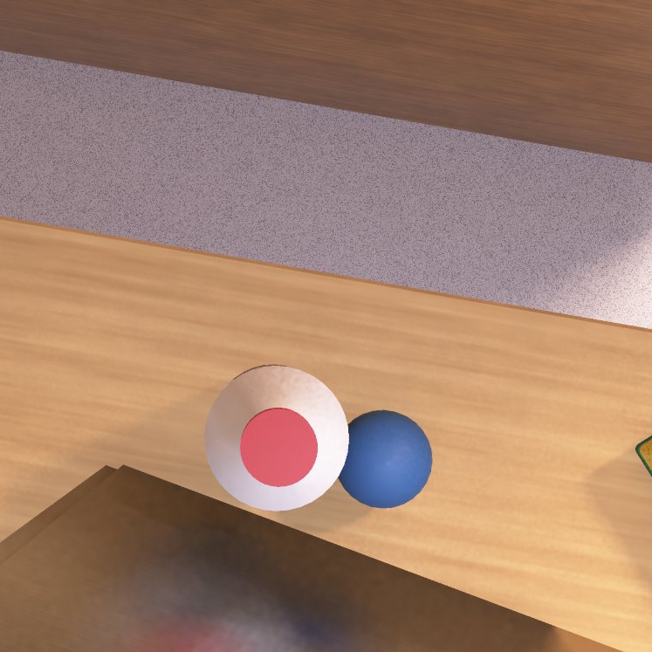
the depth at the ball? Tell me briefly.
54.6 cm, roughly.
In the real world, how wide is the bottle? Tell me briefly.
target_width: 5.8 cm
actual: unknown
6.1 cm wide.
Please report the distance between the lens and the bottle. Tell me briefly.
It's about 43.3 cm away.
